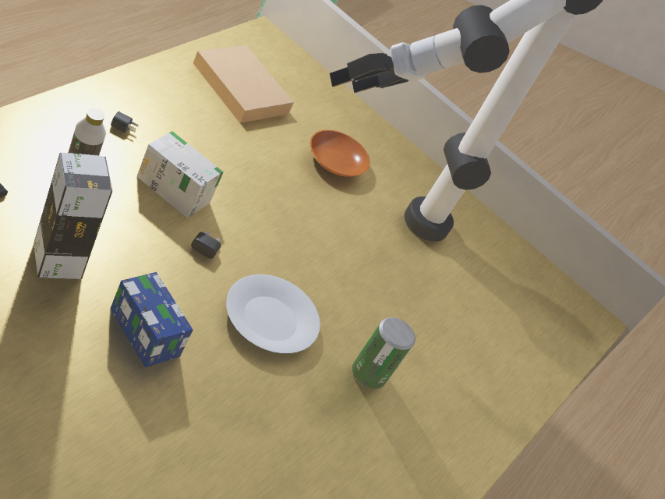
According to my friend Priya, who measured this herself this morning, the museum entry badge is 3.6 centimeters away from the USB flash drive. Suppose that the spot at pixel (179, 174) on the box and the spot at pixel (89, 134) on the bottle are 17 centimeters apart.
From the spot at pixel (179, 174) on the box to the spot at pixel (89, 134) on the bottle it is 17 centimeters.
